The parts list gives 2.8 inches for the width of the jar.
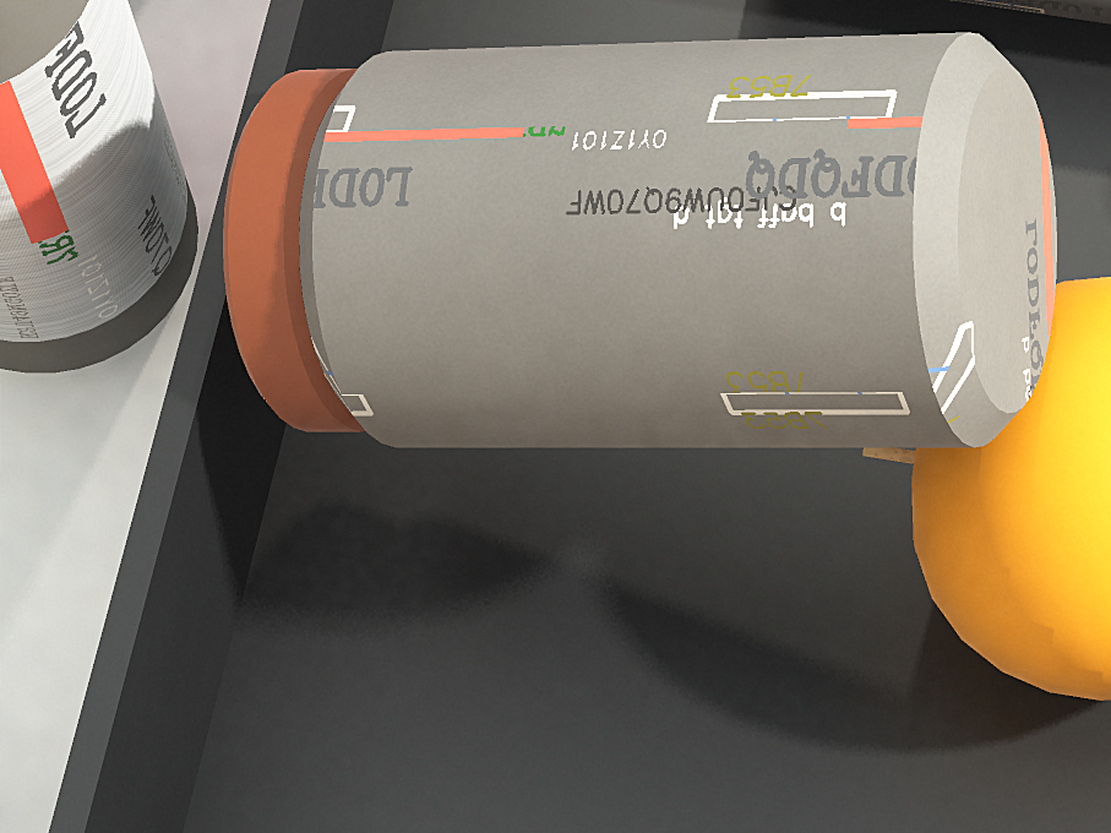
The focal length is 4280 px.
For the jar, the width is 2.8 inches.
